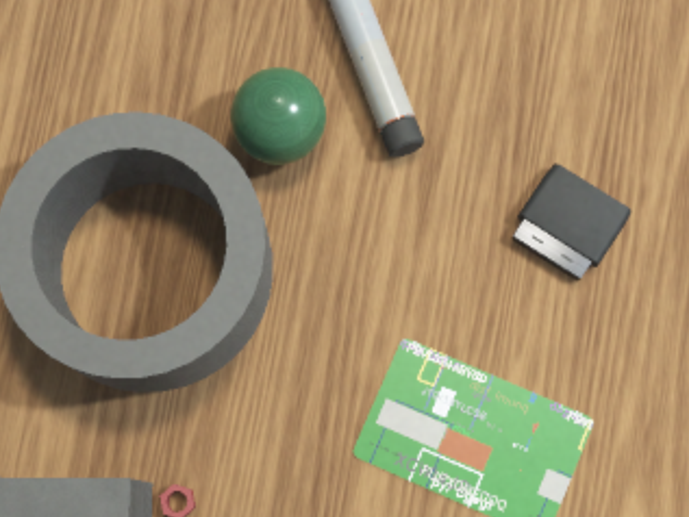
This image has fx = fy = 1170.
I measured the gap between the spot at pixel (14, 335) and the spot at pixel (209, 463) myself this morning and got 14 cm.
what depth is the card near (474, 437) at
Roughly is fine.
67 cm from the camera.

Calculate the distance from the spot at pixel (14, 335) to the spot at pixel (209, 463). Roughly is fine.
It comes to 14 cm.

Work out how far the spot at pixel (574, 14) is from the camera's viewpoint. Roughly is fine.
73 cm from the camera.

